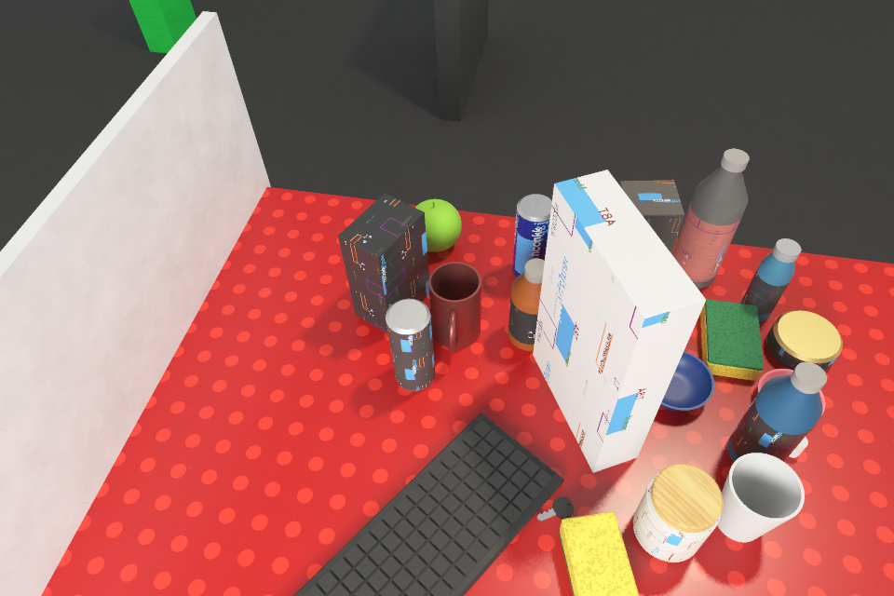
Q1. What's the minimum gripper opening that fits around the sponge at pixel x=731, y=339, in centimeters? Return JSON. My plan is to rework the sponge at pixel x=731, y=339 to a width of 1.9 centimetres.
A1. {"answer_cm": 7.5}

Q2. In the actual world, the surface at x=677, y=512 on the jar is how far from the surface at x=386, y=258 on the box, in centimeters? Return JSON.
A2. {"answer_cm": 43}

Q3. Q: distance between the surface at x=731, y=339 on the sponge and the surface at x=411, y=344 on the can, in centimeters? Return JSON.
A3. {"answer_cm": 42.3}

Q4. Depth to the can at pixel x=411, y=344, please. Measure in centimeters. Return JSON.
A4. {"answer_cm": 78.6}

